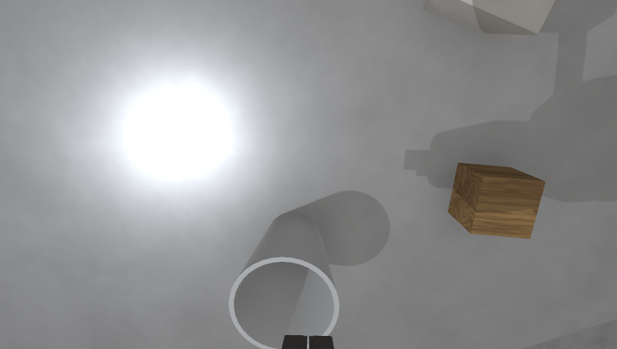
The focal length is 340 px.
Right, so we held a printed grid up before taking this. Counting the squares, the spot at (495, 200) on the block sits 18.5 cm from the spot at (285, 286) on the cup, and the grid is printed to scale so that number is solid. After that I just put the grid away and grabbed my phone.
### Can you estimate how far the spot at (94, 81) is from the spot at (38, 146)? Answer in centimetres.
8.3 cm

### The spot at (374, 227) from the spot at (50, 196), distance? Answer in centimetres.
31 cm

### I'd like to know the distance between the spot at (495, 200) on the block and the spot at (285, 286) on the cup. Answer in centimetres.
18.5 cm

